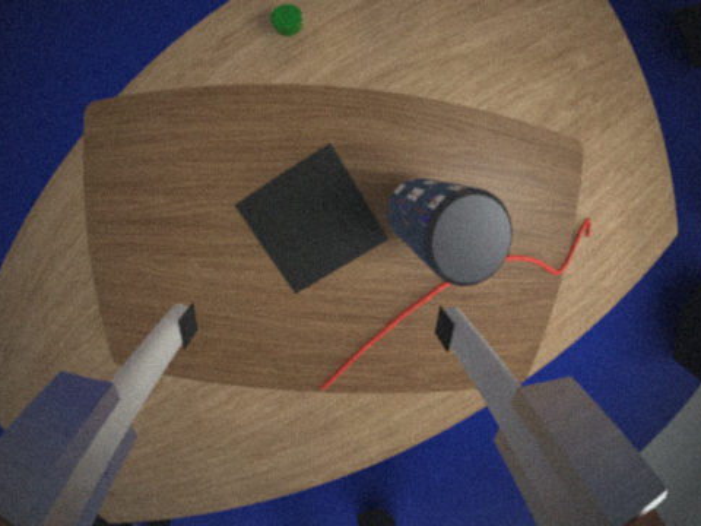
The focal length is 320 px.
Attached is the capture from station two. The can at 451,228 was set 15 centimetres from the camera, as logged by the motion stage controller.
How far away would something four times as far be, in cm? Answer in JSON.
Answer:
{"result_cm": 60}
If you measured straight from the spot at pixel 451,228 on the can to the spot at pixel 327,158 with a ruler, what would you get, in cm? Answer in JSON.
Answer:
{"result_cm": 11.7}
